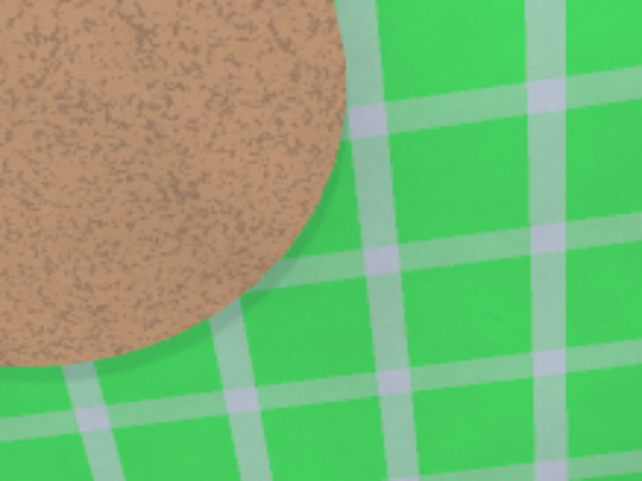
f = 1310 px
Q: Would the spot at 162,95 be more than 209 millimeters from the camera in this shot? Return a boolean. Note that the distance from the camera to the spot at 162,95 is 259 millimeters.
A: true
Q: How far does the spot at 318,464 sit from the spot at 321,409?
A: approx. 19 millimeters
